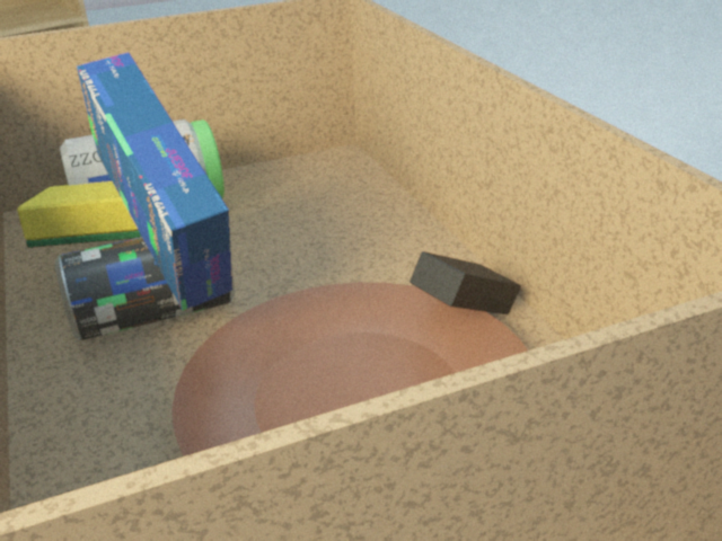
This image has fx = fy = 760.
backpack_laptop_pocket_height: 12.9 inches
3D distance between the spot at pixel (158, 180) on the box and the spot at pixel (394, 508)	11 inches
